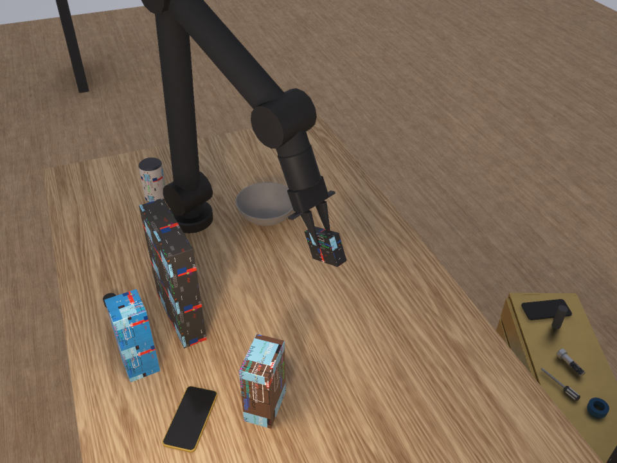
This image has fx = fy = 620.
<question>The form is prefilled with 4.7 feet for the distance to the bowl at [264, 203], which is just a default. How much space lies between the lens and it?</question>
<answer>6 feet</answer>
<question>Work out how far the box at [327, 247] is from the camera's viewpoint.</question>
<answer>4.5 feet</answer>
